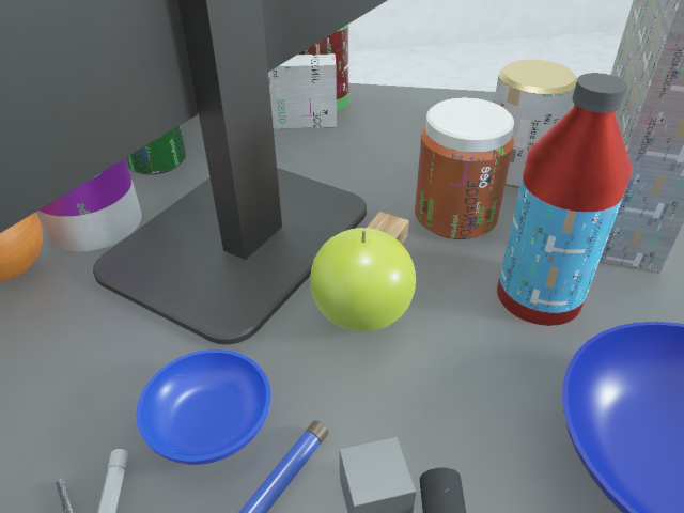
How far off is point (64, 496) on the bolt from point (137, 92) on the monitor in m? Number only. 0.255
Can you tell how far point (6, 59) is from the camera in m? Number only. 0.301
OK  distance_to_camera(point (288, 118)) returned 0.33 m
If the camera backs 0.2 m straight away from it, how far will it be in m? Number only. 0.53
